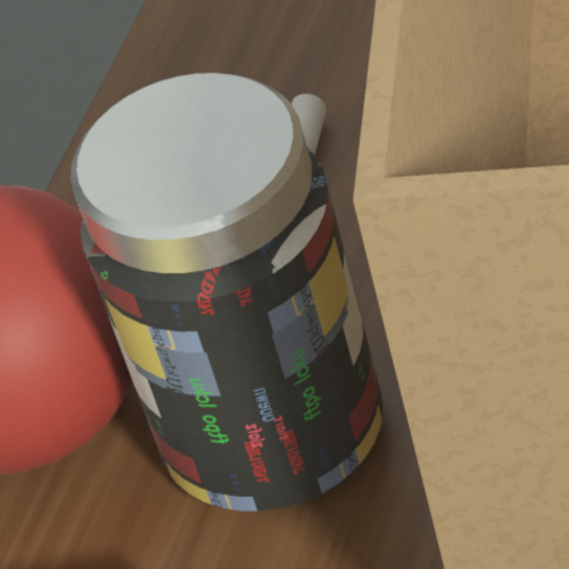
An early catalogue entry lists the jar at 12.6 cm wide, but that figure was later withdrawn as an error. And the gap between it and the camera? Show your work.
Real span: about 5.9 cm
Edge pixels: (111, 323), (346, 261)
Span in the image = sqrt((346 - 111)^2 + (323 - 261)^2) = 243 px
Focal length: about 2350 px
Distance = focal length * real span / span in the image = 2350 * 5.9 / 243 = 57.1 cm
